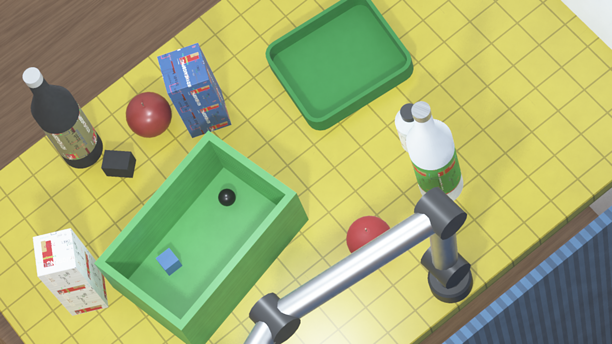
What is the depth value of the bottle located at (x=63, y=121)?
3.14m
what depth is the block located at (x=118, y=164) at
3.25m
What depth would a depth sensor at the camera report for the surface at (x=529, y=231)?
3.11m
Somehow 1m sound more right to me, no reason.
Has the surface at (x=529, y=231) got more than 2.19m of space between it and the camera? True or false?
True
